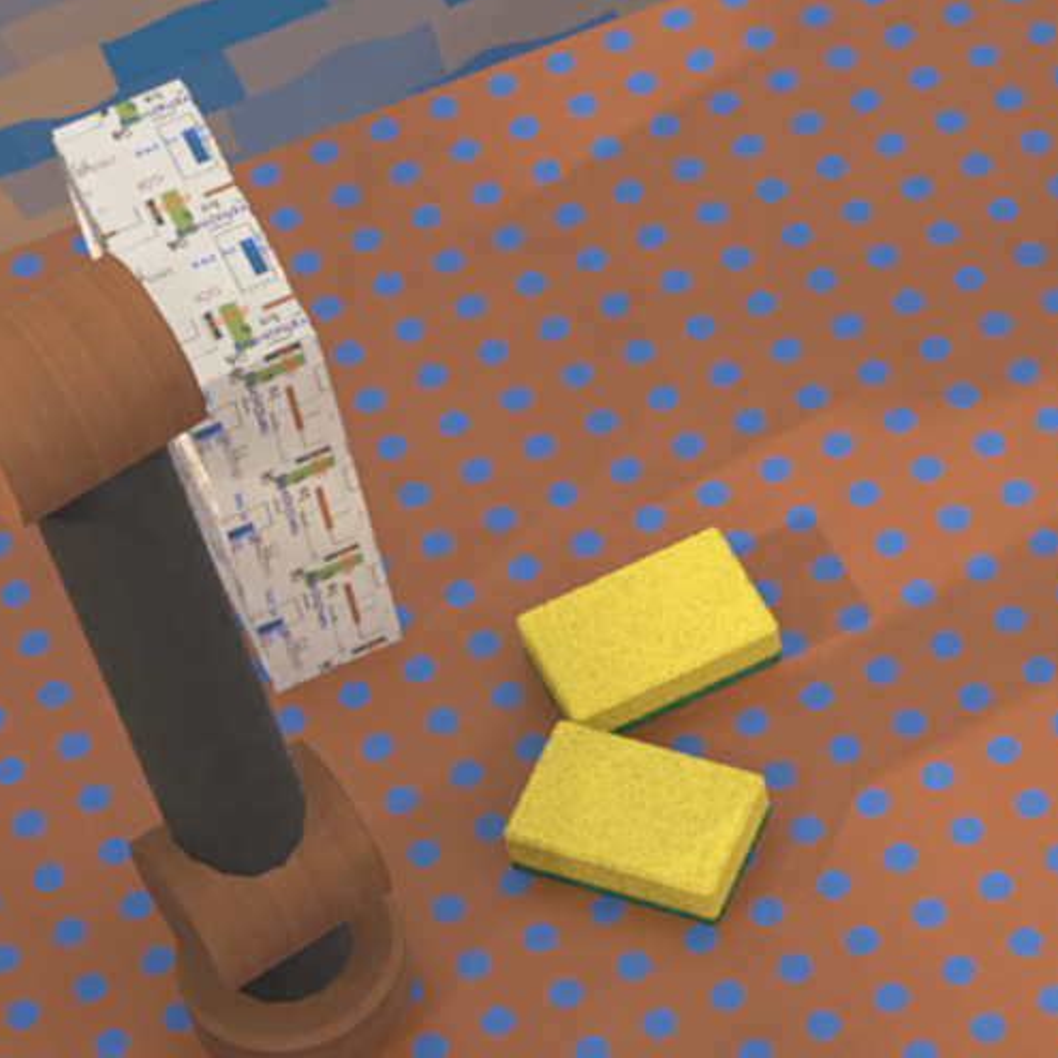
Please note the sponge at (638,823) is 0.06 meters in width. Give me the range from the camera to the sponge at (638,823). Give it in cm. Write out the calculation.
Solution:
Actual size = 6.0 cm (your figure)
Opposite edges: (615, 896), (658, 749)
Size in the image = sqrt((658 - 615)^2 + (896 - 749)^2) = 153 px
Focal length: about 5050 px
Distance = focal length * actual size / size in the image = 5050 * 6.0 / 153 = 198.0 cm
